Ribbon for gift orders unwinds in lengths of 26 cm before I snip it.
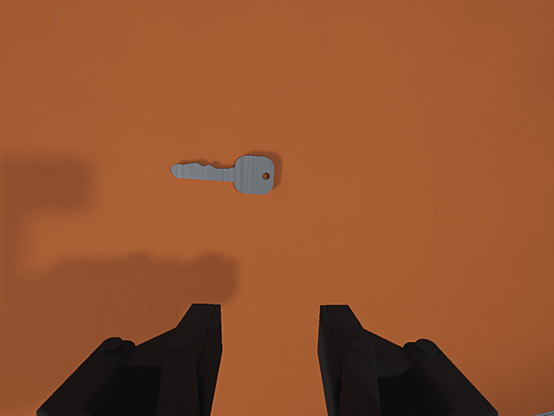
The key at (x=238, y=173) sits 20 cm from the camera.
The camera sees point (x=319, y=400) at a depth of 25 cm.
